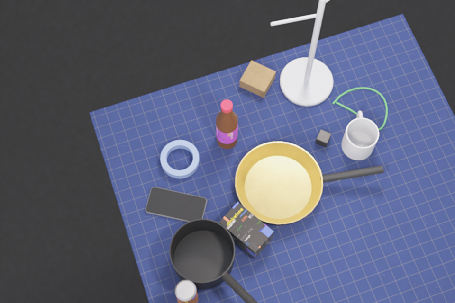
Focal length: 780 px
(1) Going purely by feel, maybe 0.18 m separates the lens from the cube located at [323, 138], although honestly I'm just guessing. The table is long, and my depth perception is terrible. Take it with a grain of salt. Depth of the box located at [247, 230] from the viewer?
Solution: roughly 2.06 m
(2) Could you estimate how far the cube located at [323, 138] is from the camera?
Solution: roughly 2.2 m
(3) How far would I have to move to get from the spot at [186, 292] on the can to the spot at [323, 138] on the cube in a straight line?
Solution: roughly 0.6 m
